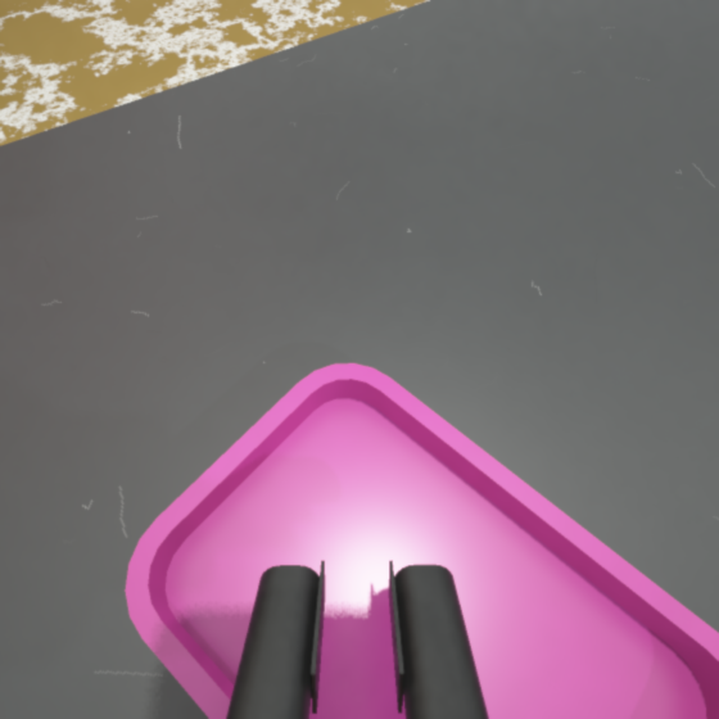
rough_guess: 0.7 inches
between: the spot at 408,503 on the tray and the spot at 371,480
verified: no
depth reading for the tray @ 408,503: 6 inches.
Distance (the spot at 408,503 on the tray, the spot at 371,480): 0.5 inches.
